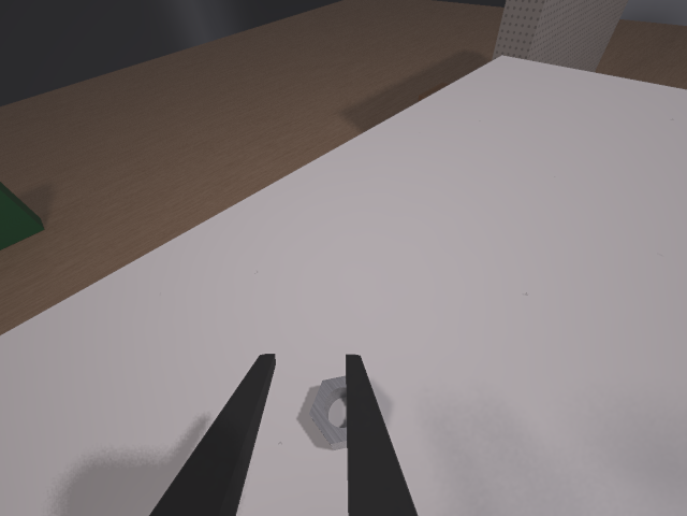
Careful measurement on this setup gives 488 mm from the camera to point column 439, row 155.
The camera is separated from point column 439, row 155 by 488 mm.
